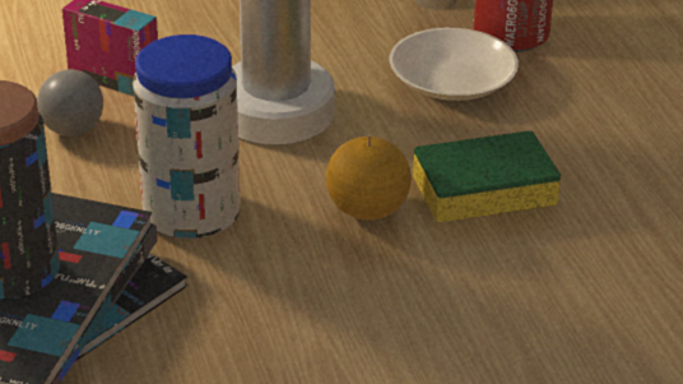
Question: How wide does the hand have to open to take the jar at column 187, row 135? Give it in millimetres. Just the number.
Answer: 78

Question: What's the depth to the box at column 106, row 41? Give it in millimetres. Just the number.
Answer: 1413

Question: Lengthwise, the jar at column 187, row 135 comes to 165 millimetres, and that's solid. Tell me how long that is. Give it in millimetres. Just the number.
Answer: 165

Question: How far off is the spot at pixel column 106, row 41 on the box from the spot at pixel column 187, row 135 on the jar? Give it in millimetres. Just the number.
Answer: 254

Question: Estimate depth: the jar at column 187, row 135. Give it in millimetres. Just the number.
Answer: 1188

